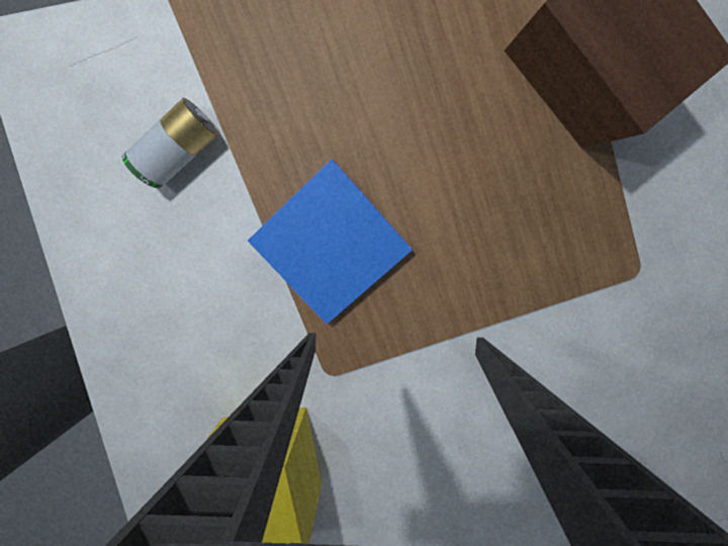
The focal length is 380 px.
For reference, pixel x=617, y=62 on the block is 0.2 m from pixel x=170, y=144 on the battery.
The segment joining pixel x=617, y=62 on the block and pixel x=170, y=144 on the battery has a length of 0.2 m.
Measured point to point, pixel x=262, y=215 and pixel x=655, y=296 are 0.228 m apart.
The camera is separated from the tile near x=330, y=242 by 0.209 m.
